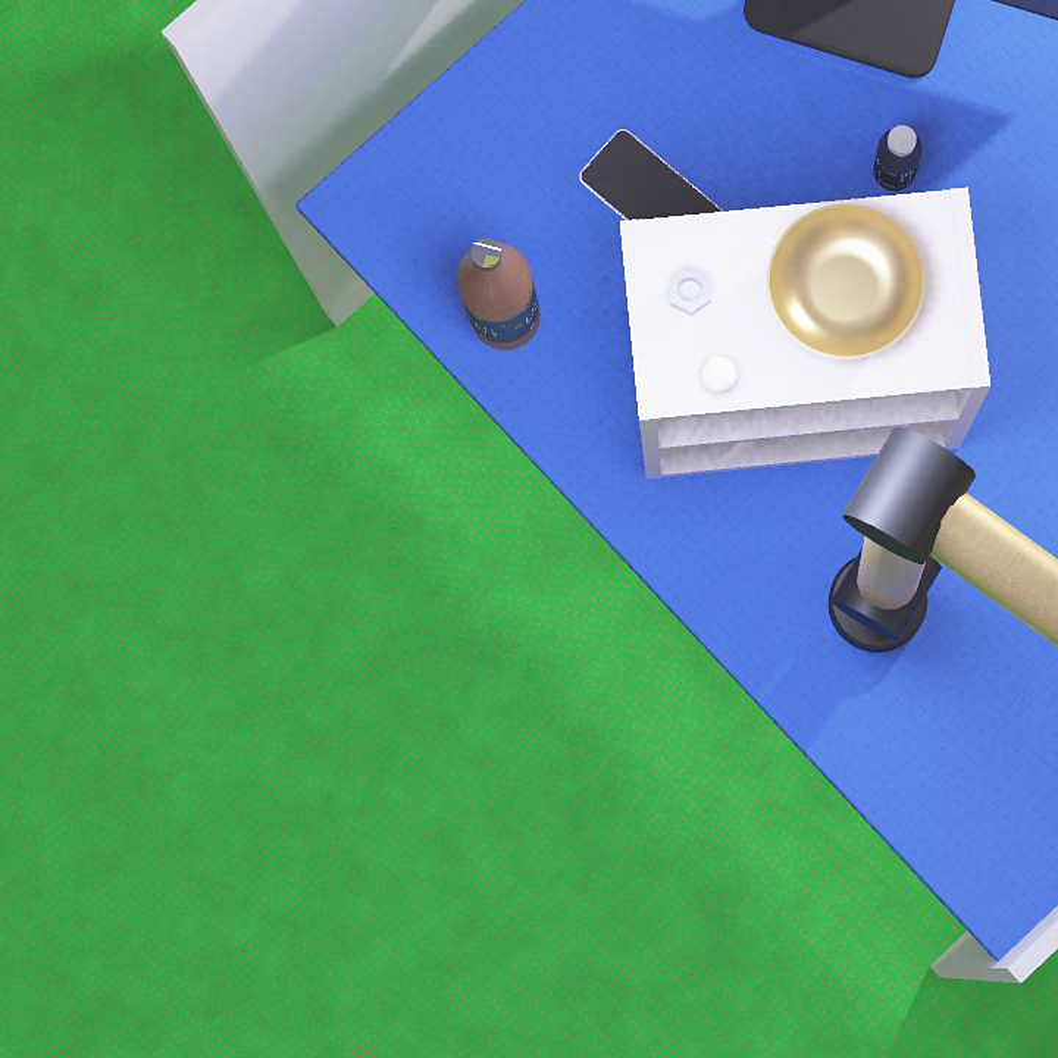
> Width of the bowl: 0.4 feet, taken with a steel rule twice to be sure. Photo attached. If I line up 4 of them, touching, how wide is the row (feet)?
1.6 feet
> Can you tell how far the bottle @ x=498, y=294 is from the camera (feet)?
8.3 feet
